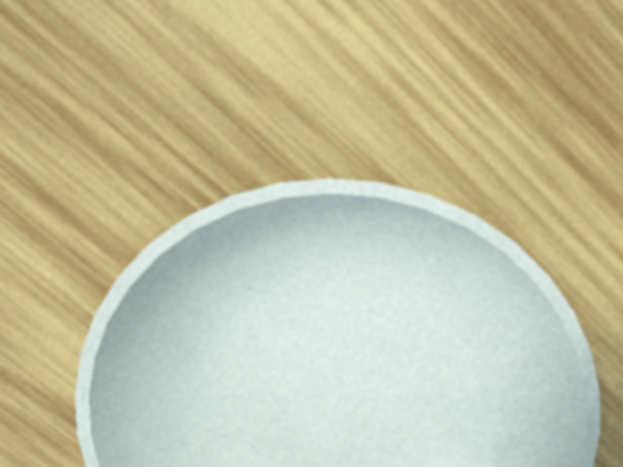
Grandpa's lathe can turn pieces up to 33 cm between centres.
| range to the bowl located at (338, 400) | 18.4 cm |
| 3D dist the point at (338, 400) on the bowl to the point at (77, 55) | 10.3 cm |
